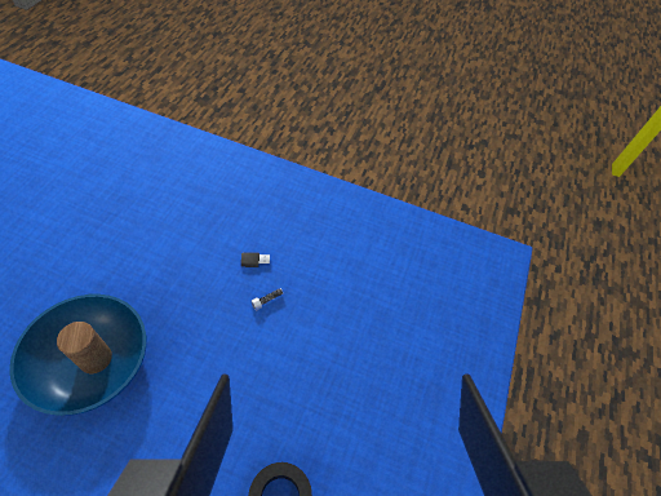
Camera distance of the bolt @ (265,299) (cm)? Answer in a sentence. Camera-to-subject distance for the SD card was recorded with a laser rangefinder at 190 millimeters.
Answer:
The camera sees the bolt @ (265,299) at a depth of 48.5cm.
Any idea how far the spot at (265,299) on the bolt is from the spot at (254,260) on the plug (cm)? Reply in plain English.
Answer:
Straight-line distance, the spot at (265,299) on the bolt to the spot at (254,260) on the plug: 5.1cm.
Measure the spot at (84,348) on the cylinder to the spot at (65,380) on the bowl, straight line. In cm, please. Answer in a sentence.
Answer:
Going straight from the spot at (84,348) on the cylinder to the spot at (65,380) on the bowl covers 6.3cm.
